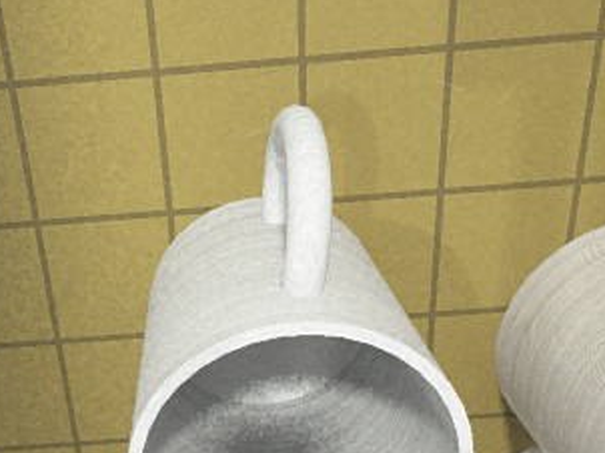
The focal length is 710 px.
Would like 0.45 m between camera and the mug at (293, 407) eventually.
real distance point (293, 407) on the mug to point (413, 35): 0.128 m
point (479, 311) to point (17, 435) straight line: 0.176 m
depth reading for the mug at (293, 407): 0.253 m
